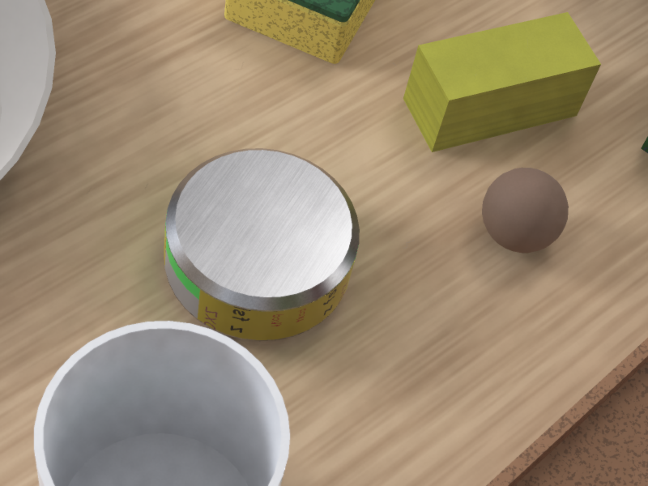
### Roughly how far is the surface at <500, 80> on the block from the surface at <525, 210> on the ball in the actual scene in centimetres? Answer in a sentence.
Measured in 3D, the distance from the surface at <500, 80> on the block to the surface at <525, 210> on the ball is 7 centimetres.

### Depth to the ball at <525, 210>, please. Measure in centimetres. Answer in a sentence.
The ball at <525, 210> is at a depth of 57 centimetres.

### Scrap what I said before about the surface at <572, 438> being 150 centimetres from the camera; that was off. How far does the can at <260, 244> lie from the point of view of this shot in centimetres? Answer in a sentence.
In camera coordinates, the can at <260, 244> has a depth of 54 centimetres.

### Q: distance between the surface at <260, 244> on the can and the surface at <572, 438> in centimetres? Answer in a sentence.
In the real scene, the surface at <260, 244> on the can and the surface at <572, 438> are separated by 16 centimetres, point to point.

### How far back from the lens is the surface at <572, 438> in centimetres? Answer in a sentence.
Along the camera's viewing axis, the surface at <572, 438> is 55 centimetres out.

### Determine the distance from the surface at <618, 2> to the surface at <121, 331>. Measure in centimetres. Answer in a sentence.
The vector from the surface at <618, 2> to the surface at <121, 331> has a length of 38 centimetres.

